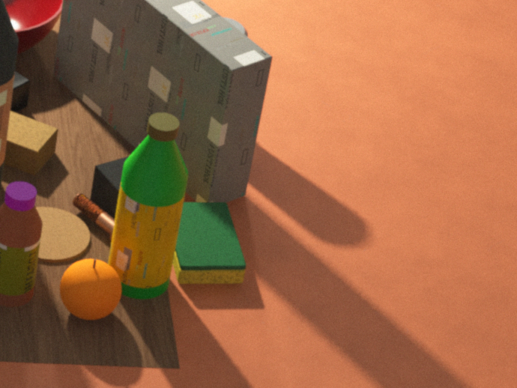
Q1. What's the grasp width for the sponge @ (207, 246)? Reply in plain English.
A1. It's about 0.07 m across.

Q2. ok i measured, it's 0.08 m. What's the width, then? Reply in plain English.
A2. 0.08 m wide.

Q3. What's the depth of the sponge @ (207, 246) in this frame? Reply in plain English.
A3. It's 2.95 m away.

